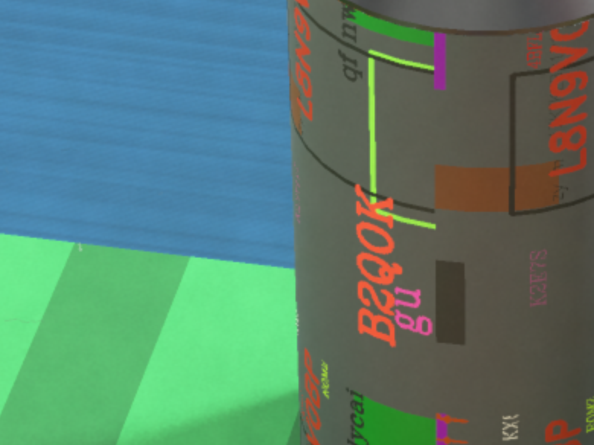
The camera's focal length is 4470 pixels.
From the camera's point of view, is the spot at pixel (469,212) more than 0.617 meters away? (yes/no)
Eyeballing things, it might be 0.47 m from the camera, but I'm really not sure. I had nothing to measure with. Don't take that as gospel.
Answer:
yes
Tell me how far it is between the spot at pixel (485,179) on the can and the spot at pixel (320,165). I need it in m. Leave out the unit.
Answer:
0.032
